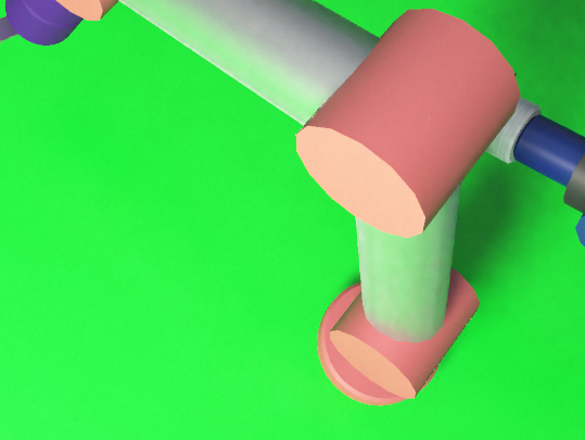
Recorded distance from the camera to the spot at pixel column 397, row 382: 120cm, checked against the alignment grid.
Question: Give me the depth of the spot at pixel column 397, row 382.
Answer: 120cm

